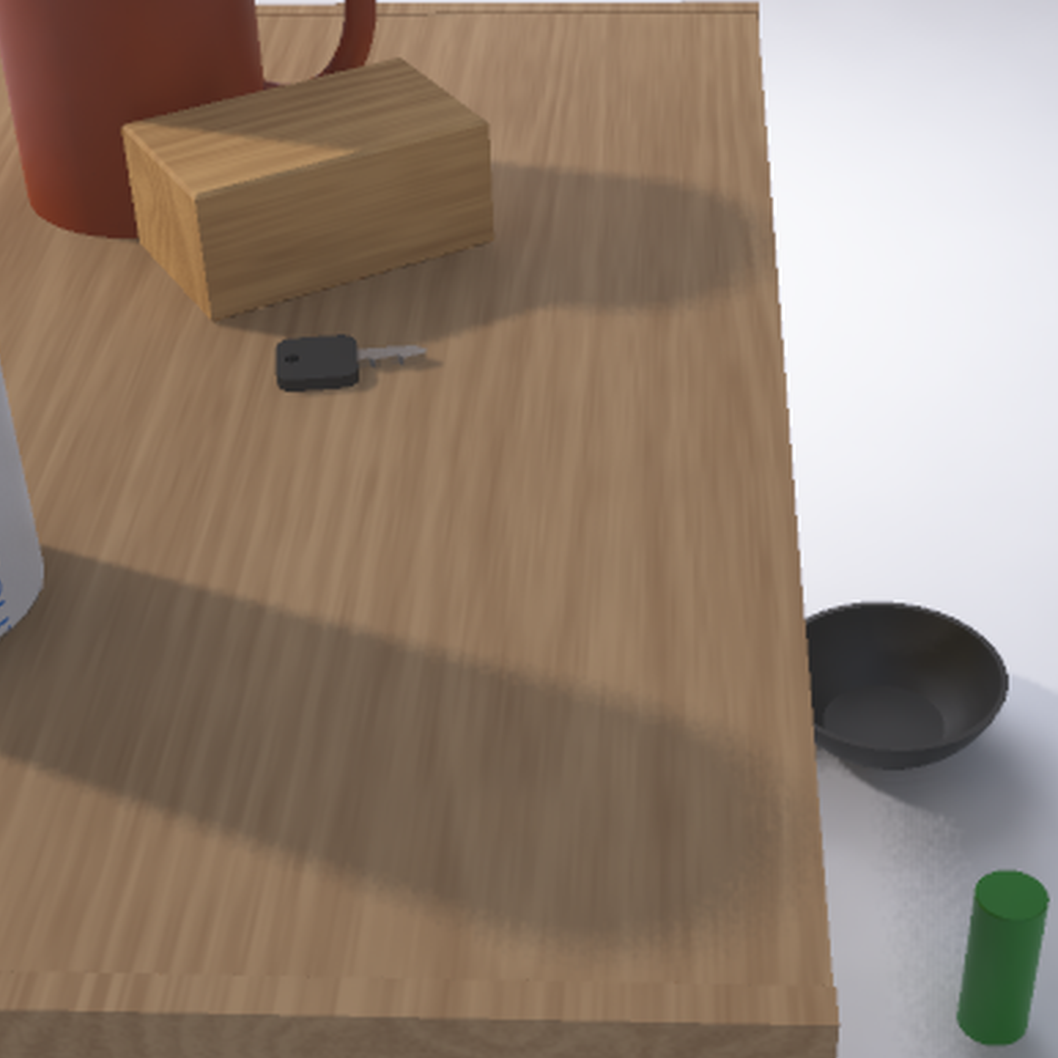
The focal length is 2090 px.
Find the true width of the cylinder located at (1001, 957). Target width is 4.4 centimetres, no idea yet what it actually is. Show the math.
Distance ≈ 75.3 cm
Edge pixels: (967, 952), (1037, 964)
Size in the image = sqrt((1037 - 967)^2 + (964 - 952)^2) = 71 px
True size = distance * size in the image / focal length = 75.3 * 71 / 2090 = 2.6 cm
